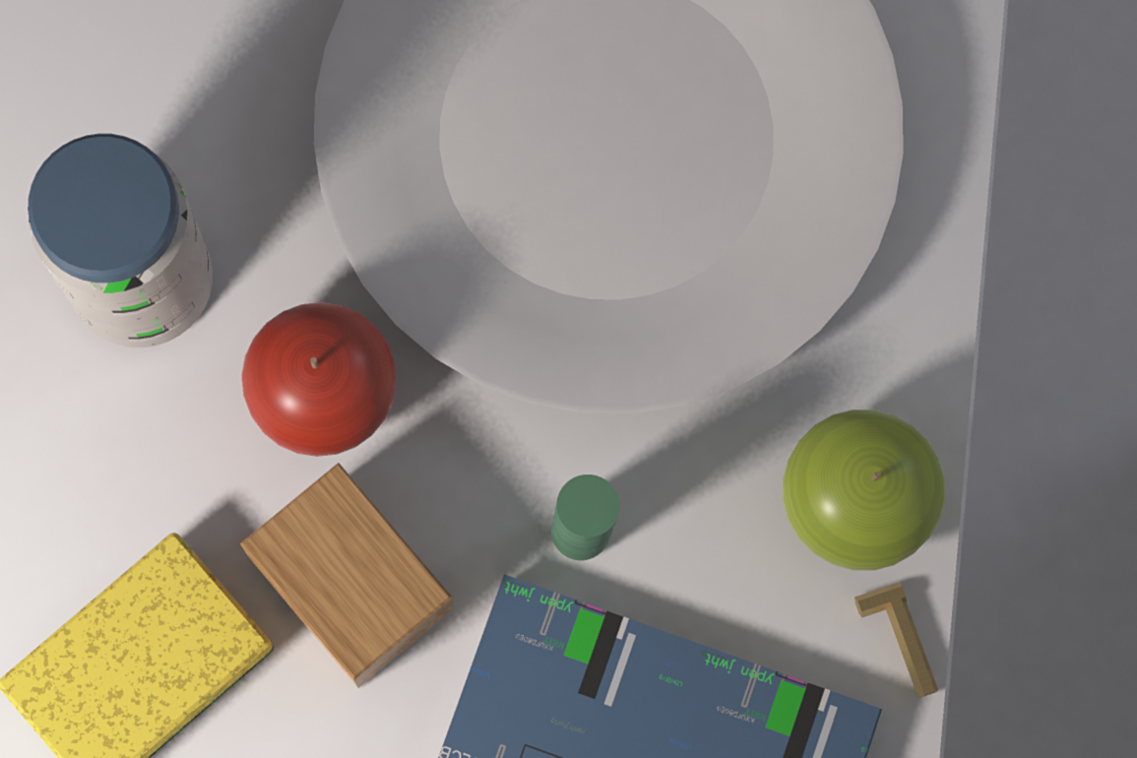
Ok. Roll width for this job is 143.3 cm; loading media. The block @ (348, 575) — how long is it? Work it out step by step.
Depth ≈ 111.5 cm
Opposite edges: (289, 503), (407, 645)
Span in the image = √((407 − 289)² + (645 − 503)²) = 185 px
Focal length ≈ 2690 px
Real span = depth × span in the image ÷ focal length = 111.5 × 185 ÷ 2690 = 7.7 cm
